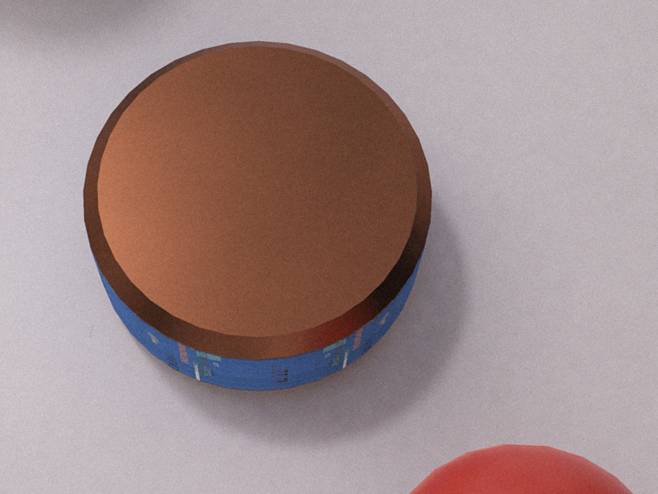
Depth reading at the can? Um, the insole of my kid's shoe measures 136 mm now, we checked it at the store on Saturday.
~304 mm
